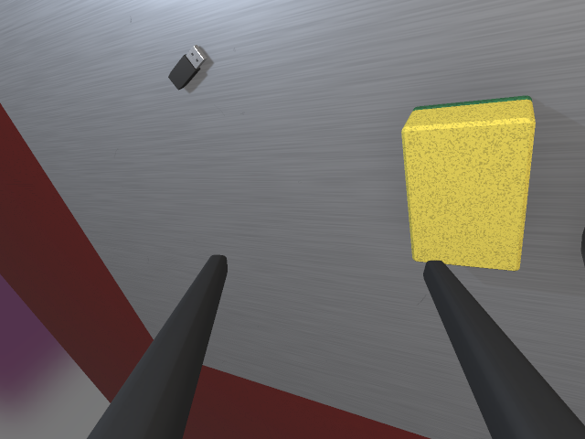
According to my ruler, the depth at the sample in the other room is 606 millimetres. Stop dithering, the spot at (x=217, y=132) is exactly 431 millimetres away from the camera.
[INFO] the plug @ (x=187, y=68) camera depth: 386 millimetres
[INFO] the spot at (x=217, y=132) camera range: 431 millimetres
